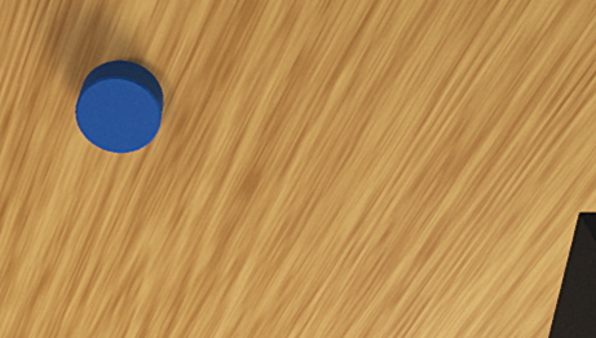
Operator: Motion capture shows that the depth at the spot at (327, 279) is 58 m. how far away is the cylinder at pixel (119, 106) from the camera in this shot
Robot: 0.463 m
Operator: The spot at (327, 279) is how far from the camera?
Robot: That 58 m doesn't fit this picture. I'd estimate 0.554 m.
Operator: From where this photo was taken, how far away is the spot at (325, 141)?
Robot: 0.505 m
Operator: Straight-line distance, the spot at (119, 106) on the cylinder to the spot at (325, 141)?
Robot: 0.116 m
